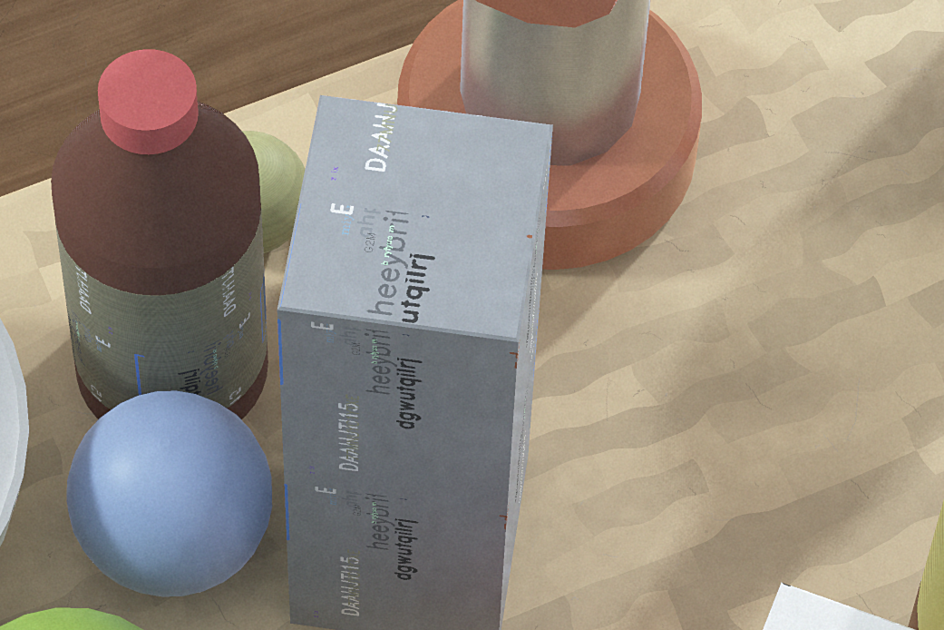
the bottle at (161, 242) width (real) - 6.4 cm
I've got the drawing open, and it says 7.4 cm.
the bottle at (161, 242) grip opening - 7.4 cm
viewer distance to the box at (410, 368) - 120.7 cm
